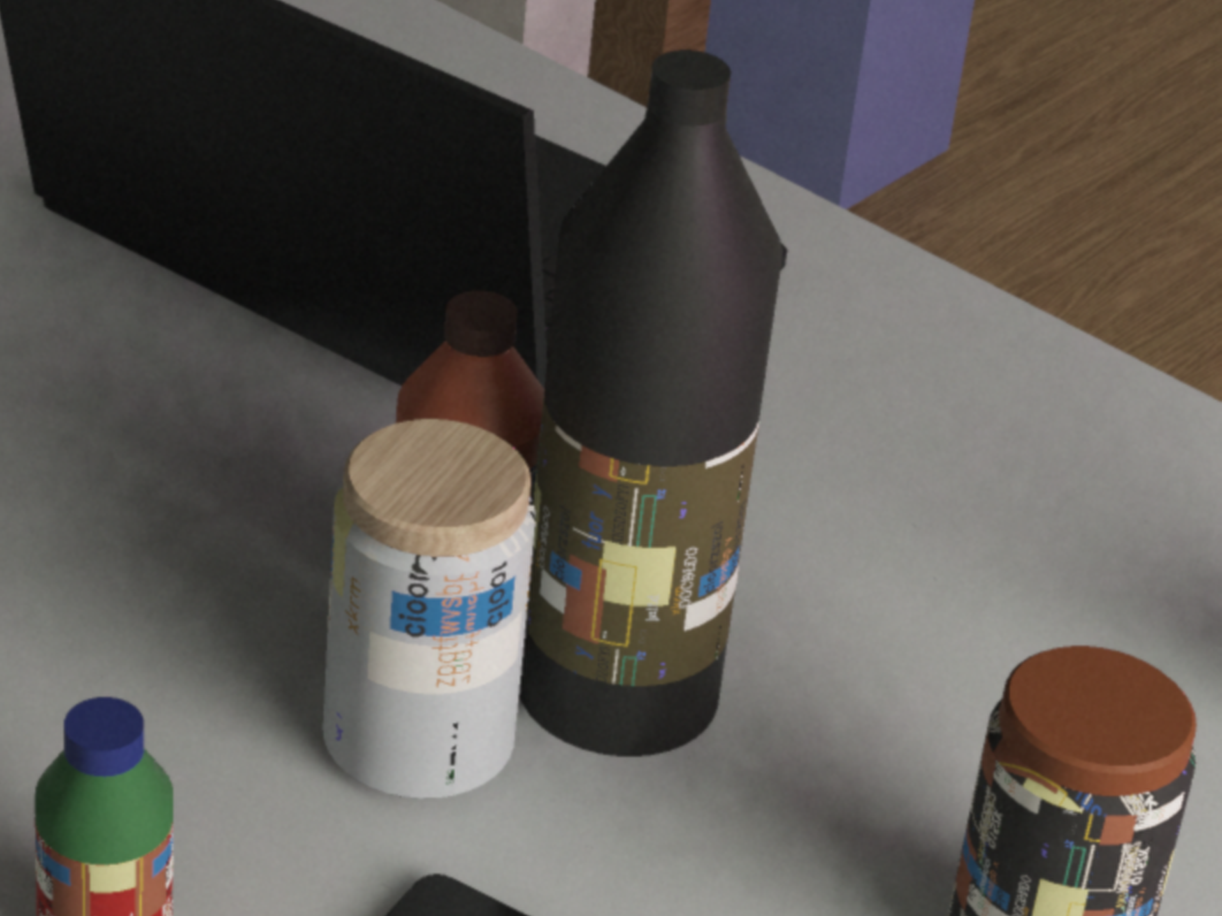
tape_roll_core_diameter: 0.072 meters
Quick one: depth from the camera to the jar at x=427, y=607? In camera coordinates, the jar at x=427, y=607 has a depth of 1.28 meters.
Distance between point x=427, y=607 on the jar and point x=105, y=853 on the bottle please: In the real scene, point x=427, y=607 on the jar and point x=105, y=853 on the bottle are separated by 0.17 meters, point to point.
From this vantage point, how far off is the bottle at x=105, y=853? In camera coordinates, the bottle at x=105, y=853 has a depth of 1.21 meters.
